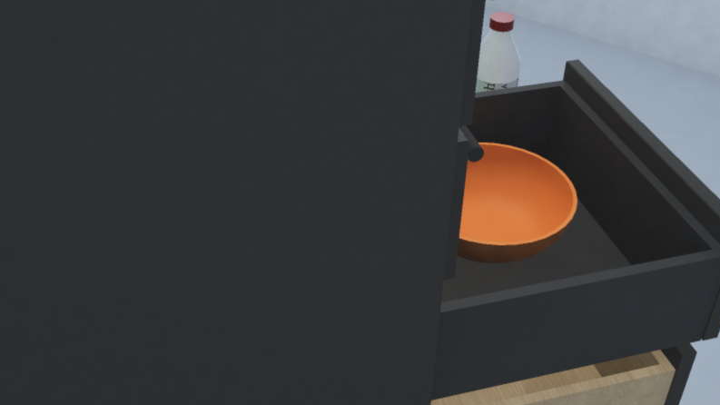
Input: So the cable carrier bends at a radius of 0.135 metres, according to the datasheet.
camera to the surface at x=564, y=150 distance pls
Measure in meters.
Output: ~0.786 metres.
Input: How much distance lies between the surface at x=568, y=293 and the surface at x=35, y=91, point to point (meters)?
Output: ~0.351 metres.
